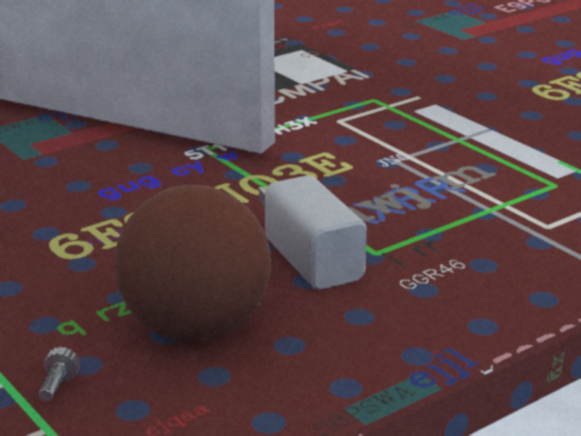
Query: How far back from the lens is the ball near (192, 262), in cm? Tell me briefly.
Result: It's about 41.2cm away.
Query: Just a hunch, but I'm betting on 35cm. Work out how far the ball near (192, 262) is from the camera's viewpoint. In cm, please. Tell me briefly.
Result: Maybe 41.2cm.
